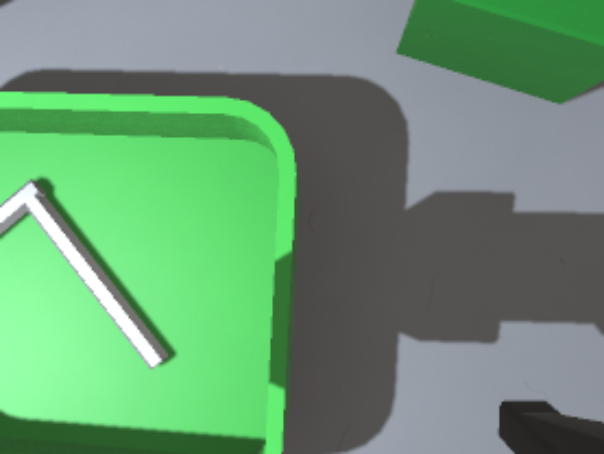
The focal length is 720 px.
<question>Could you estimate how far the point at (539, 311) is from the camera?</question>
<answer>About 0.232 m.</answer>
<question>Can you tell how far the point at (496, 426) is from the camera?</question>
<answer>Estimated at 0.231 m.</answer>
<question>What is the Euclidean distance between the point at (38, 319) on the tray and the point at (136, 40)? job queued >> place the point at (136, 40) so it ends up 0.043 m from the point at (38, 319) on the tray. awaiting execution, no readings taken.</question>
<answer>~0.098 m</answer>
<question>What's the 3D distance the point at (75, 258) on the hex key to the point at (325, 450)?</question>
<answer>Looks like 0.101 m.</answer>
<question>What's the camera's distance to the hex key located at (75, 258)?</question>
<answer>Looks like 0.225 m.</answer>
